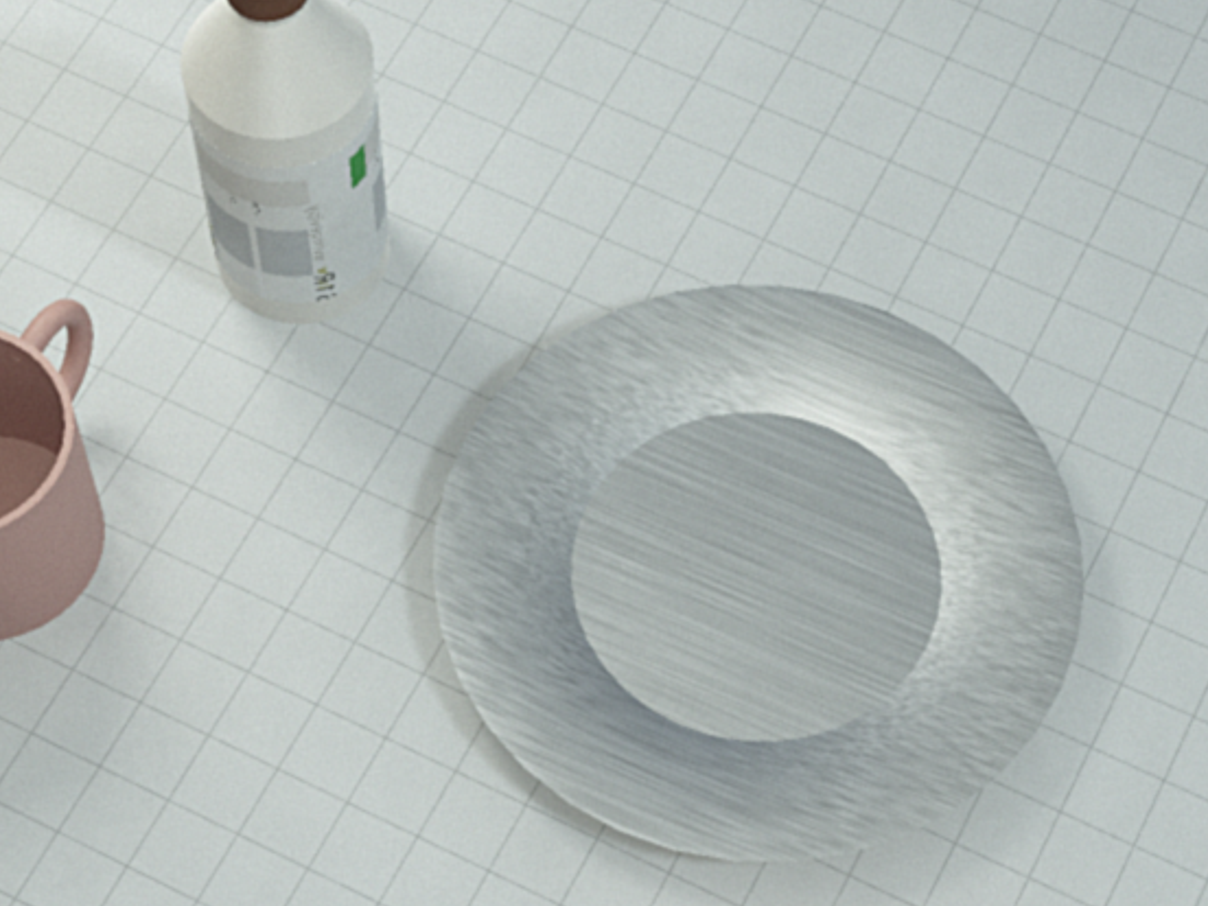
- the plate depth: 1.076m
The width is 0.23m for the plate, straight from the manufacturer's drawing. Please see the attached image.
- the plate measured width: 0.23m
